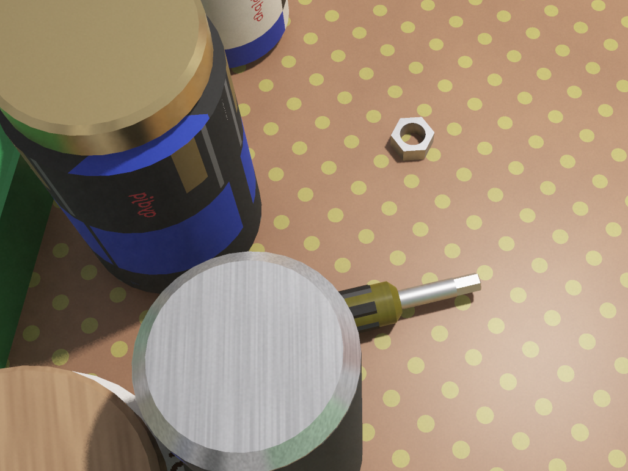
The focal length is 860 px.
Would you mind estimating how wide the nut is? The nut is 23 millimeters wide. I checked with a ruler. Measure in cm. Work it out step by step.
Physical size ≈ 2.3 cm (your figure)
No estimate is needed, so the answer is 2.3 cm.
